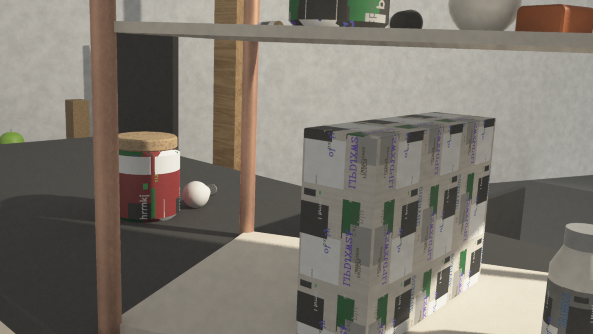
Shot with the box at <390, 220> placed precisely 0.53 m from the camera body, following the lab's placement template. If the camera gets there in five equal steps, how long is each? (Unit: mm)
106 mm
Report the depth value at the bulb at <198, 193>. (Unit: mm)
1025 mm
